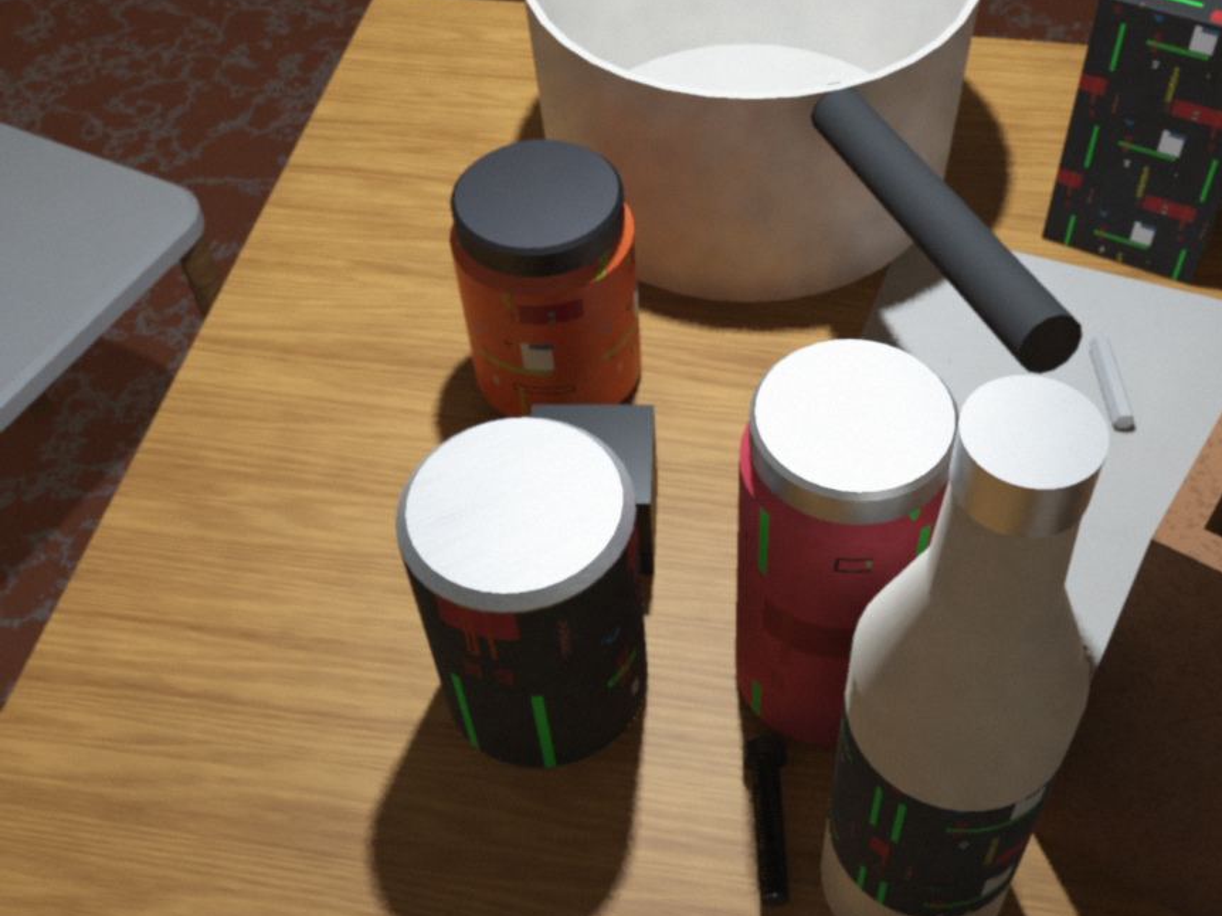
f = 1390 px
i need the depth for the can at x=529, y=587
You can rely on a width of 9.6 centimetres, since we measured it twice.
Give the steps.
Actual size ≈ 9.6 cm (as stated)
Edges: (415, 602), (641, 585)
Apparent size = √((641 - 415)² + (602 - 585)²) = 227 px
Depth = focal length · actual size / apparent size = 1390 · 9.6 / 227 = 58.8 cm
